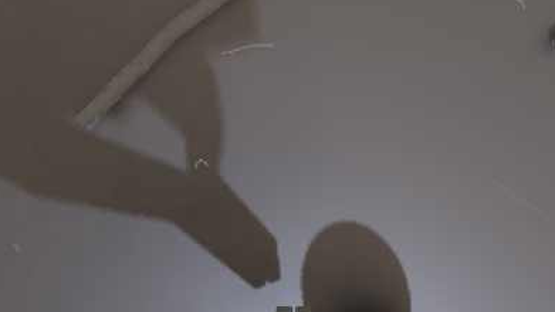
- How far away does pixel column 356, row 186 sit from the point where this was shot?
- 13.4 cm.
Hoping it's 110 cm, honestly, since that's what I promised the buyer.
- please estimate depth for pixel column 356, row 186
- 13.4 cm.
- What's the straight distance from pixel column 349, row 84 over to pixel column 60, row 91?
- 7.4 cm.
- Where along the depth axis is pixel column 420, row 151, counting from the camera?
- 13.7 cm.
